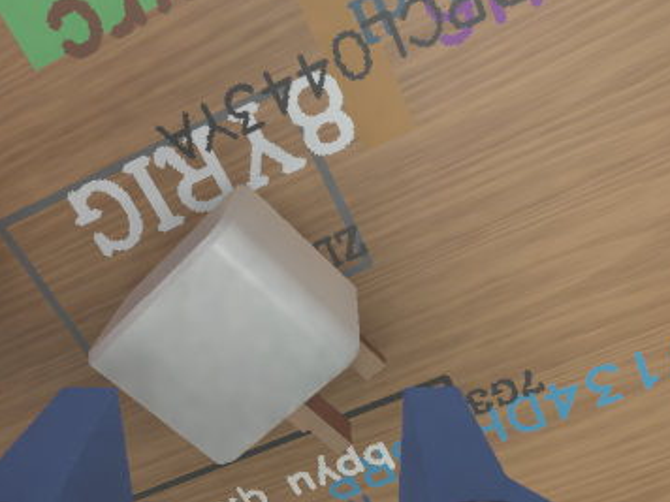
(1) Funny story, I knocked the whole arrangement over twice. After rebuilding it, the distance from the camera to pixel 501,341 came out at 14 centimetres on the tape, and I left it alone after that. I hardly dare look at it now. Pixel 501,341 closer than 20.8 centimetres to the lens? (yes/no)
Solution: Yes.
